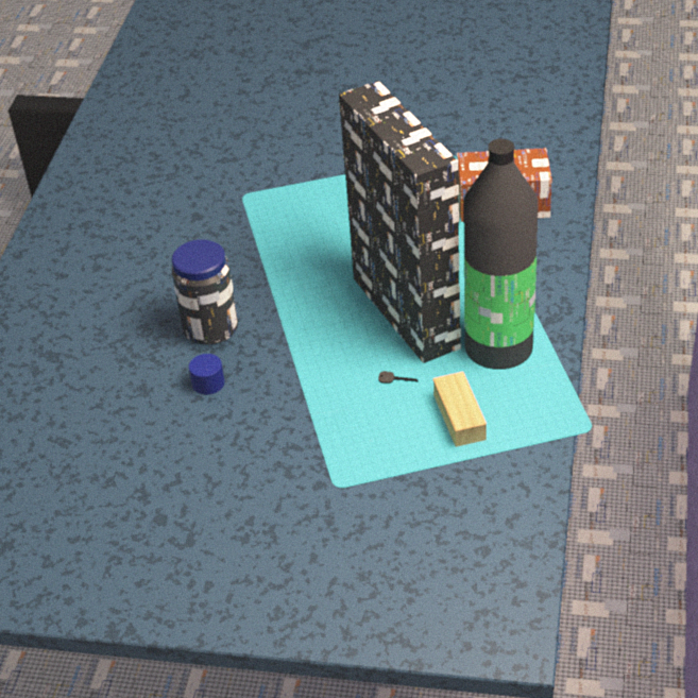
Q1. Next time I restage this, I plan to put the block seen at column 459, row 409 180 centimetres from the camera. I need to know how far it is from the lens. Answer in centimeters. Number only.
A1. 177

